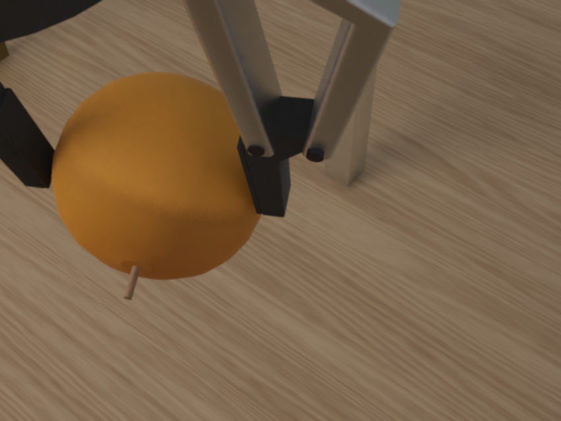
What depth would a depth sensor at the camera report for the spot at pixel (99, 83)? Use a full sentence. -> Measured from the camera, the spot at pixel (99, 83) is 1.786 metres away.
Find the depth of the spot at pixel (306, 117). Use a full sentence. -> The depth at the spot at pixel (306, 117) is 0.191 metres.
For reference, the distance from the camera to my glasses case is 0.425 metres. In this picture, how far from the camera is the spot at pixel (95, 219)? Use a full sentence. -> The spot at pixel (95, 219) sits 0.221 metres from the camera.
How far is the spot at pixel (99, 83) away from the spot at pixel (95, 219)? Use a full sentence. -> The Euclidean distance from the spot at pixel (99, 83) to the spot at pixel (95, 219) measures 1.635 metres.
